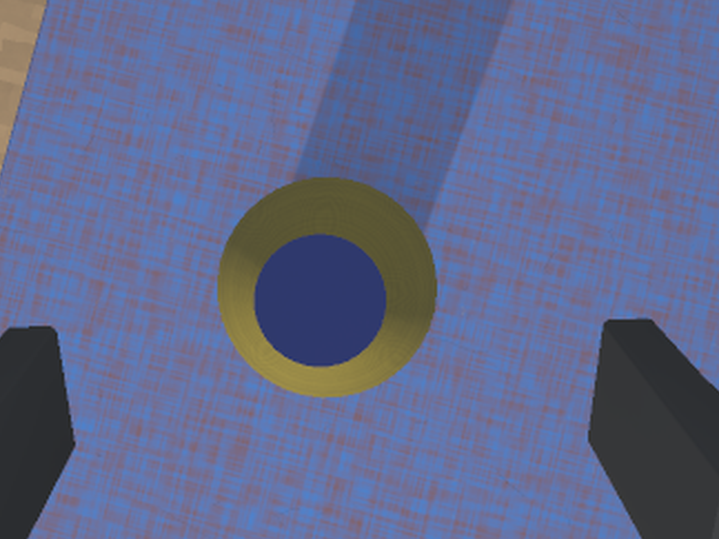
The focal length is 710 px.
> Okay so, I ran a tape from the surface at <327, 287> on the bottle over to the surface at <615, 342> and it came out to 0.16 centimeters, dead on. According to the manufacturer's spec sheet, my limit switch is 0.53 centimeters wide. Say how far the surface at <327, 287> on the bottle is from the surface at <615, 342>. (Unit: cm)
About 7 centimeters, going by the photo. Is 0.16 centimeters a typo?
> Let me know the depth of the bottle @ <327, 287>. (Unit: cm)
16.1 centimeters
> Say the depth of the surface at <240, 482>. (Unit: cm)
34.6 centimeters
